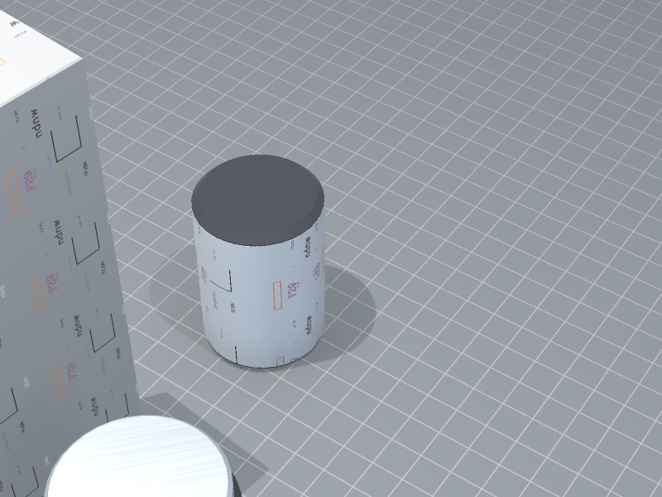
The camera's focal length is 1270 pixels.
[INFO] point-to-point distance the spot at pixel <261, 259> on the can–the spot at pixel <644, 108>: 0.38 metres
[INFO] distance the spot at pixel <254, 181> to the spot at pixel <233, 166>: 0.02 metres
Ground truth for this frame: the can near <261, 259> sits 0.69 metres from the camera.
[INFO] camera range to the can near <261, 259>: 0.69 metres
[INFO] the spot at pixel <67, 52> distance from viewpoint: 0.51 metres
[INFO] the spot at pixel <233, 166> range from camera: 0.72 metres
